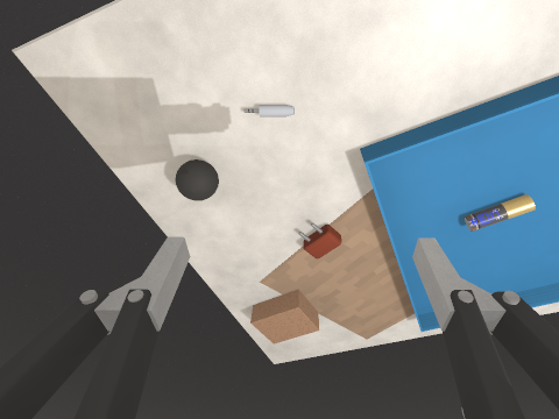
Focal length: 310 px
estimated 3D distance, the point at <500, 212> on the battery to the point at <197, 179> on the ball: 12 inches
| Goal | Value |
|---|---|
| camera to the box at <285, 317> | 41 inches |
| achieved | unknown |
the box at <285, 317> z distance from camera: 17 inches
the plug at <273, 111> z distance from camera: 11 inches
